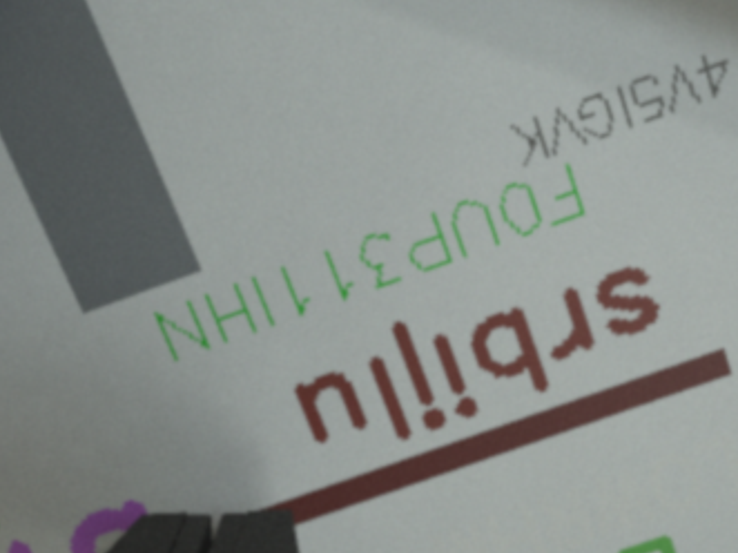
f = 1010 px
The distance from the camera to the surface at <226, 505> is 10.8 cm.
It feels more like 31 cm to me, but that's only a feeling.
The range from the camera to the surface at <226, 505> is 10.8 cm.
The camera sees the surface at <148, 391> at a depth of 10.5 cm.
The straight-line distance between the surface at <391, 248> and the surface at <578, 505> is 3.5 cm.
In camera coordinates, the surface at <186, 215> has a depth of 10.1 cm.
